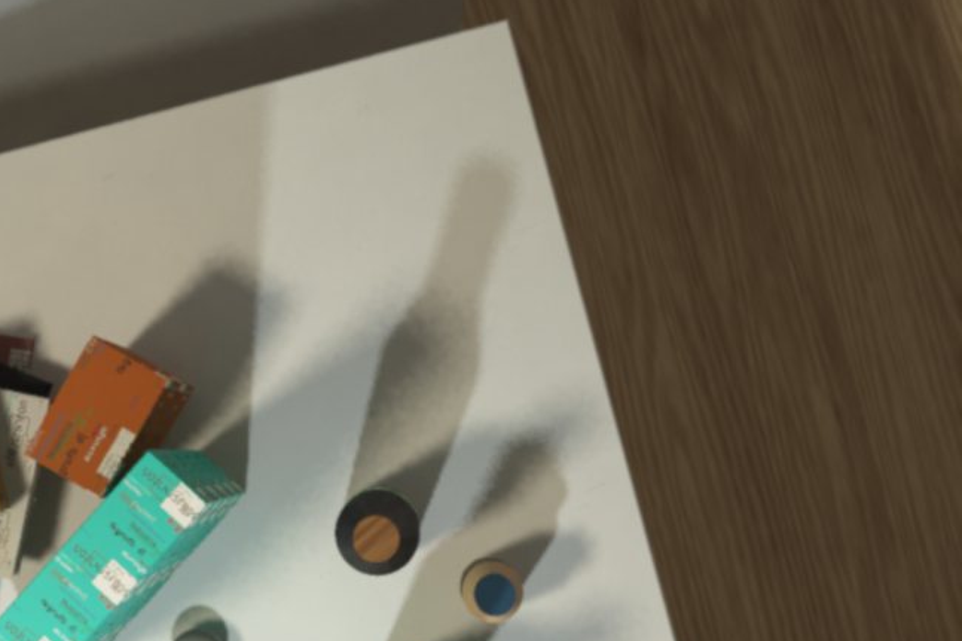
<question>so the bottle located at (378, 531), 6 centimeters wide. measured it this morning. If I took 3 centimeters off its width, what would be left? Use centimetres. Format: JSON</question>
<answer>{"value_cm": 3}</answer>
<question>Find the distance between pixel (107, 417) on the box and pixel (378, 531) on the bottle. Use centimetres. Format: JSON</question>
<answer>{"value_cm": 21}</answer>
